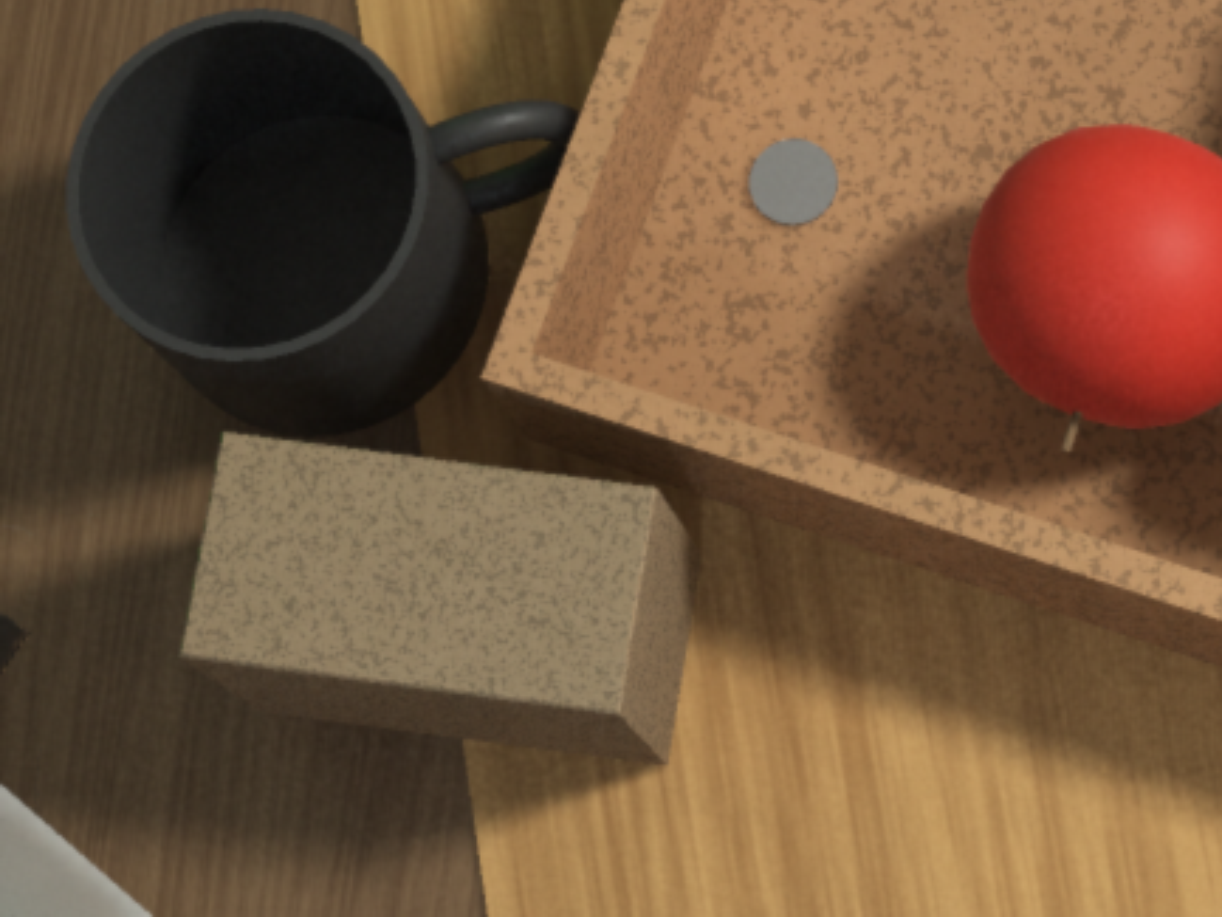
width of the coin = 0.022 metres
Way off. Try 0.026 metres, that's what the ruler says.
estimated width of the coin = 0.026 metres
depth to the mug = 1.404 metres
